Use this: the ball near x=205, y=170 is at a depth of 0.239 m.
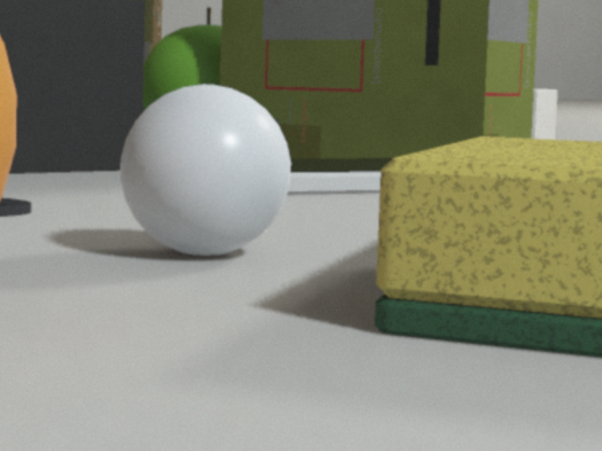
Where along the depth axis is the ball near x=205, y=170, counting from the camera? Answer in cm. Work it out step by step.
Depth ≈ 23.9 cm (as stated)
There's nothing to calculate: the depth is 23.9 cm.
